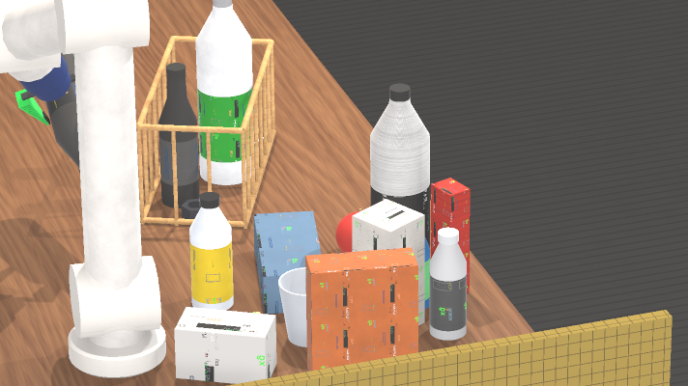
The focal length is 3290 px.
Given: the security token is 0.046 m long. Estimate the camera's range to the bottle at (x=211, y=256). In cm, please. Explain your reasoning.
Actual size ≈ 17.7 cm
Endpoints: (209, 192), (212, 308)
Apparent size = √((212 − 209)² + (308 − 192)²) = 116 px
Distance from the camera = focal length × actual size / apparent size = 3290 × 17.7 / 116 = 502.0 cm
